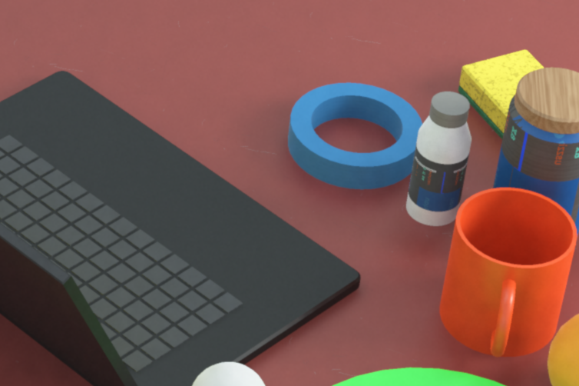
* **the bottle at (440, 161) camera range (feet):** 6.1
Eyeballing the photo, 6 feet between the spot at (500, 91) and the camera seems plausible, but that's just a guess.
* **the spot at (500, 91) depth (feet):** 6.6
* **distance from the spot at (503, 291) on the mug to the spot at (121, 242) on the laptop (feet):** 1
